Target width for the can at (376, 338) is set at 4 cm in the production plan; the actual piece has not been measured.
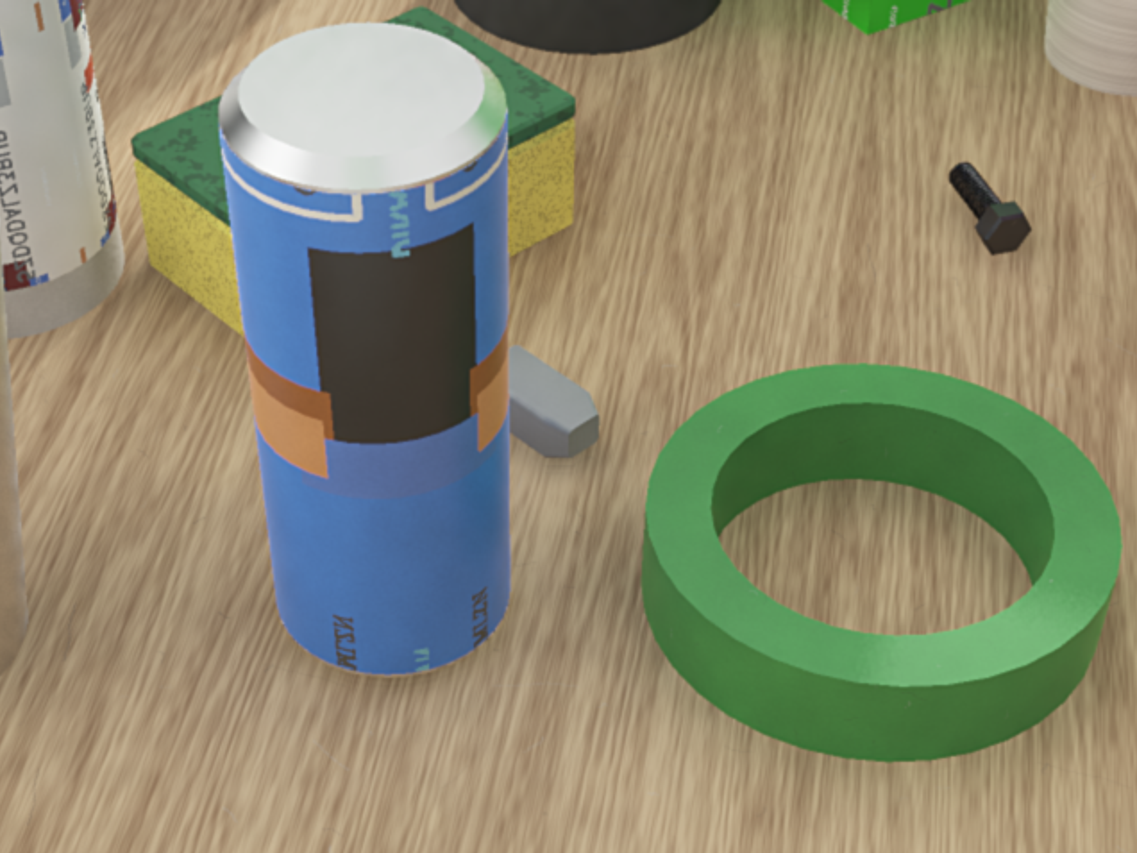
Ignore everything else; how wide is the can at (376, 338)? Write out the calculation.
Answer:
Depth ~ 41.6 cm
Opposite edges: (247, 351), (508, 349)
Apparent size = sqrt((508 - 247)**2 + (351 - 349)**2) = 261 px
Focal length ~ 2120 px
Real size = depth * apparent size / focal length = 41.6 * 261 / 2120 = 5.1 cm
